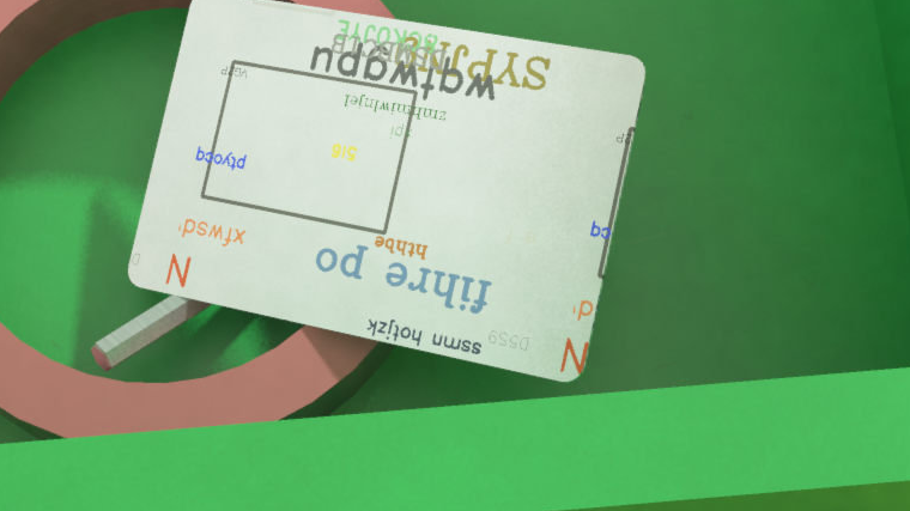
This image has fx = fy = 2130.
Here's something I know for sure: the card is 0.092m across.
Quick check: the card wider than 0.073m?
Yes.
